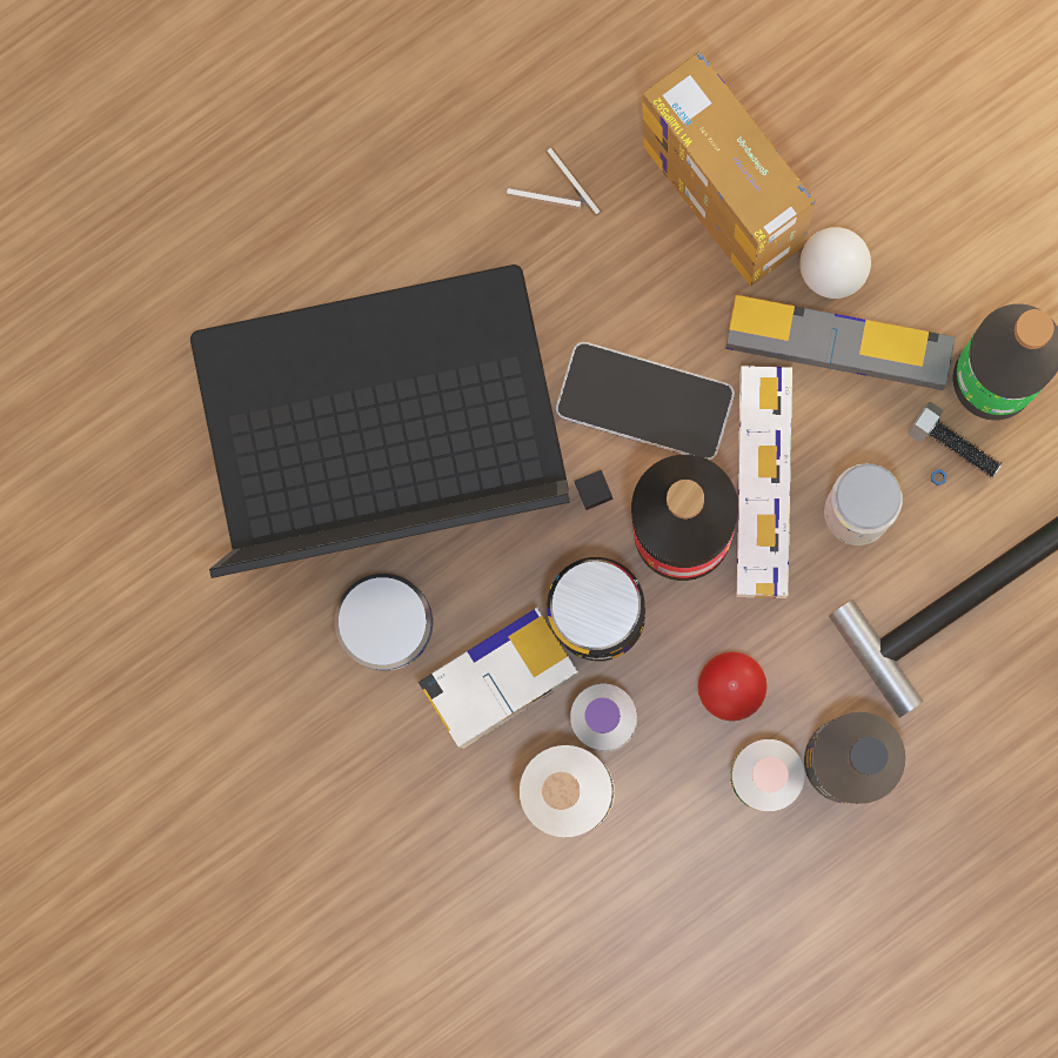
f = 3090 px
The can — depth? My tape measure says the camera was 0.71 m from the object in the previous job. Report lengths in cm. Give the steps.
Real size ≈ 8.5 cm
Endpoints: (335, 622), (432, 622)
Size in the image = 432 − 335 = 97 px
Depth = focal length × real size / size in the image = 3090 × 8.5 / 97 = 270.8 cm
